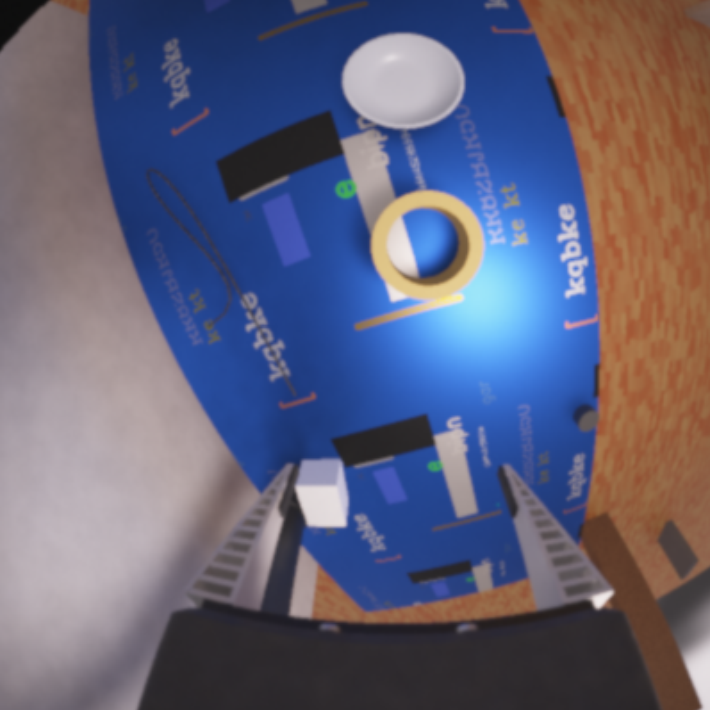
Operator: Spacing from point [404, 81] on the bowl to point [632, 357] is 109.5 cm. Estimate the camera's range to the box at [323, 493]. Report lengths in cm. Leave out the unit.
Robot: 35.1
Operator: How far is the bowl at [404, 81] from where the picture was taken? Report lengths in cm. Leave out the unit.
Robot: 22.5
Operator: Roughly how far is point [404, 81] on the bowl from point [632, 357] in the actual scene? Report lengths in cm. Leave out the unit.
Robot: 109.5
